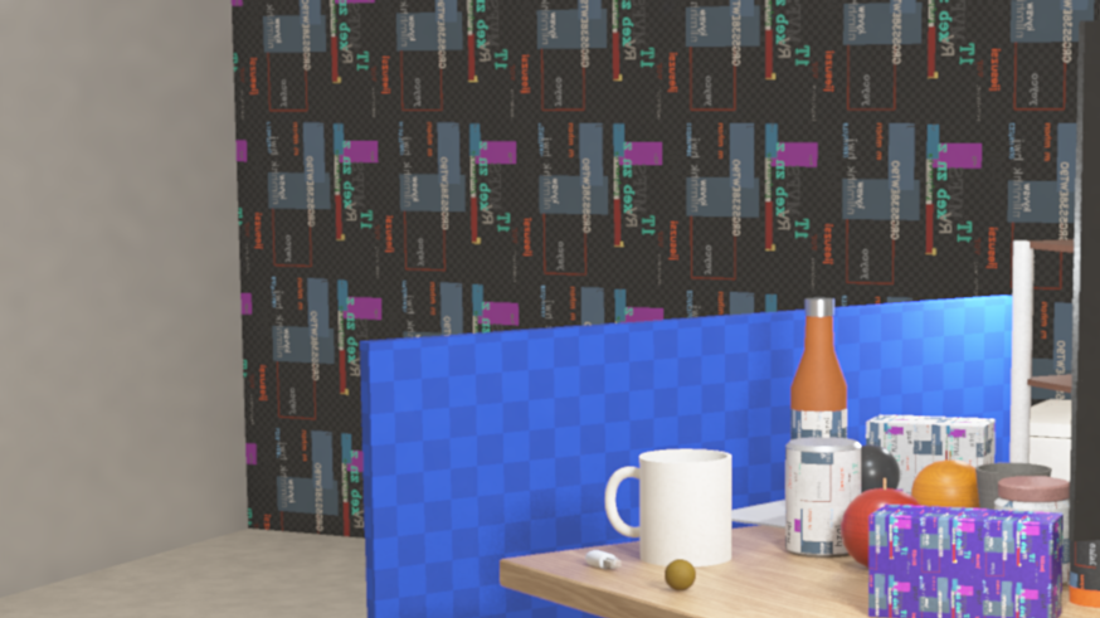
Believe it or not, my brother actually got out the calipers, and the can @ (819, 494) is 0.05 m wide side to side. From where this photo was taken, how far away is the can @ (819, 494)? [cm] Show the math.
True span: about 5.0 cm (given)
Edges: (785, 497), (855, 497)
Apparent span = 855 - 785 = 70 px
Focal length: about 2500 px
Distance from the camera = focal length * true span / apparent span = 2500 * 5.0 / 70 = 178.6 cm
